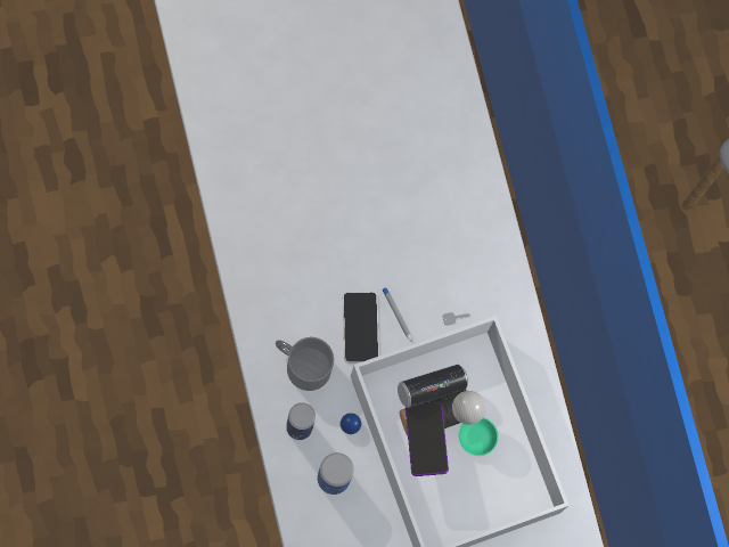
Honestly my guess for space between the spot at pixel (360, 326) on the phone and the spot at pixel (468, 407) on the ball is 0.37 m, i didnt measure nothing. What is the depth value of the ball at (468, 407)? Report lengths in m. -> 4.49
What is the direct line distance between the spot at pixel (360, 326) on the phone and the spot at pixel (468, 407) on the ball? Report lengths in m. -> 0.3
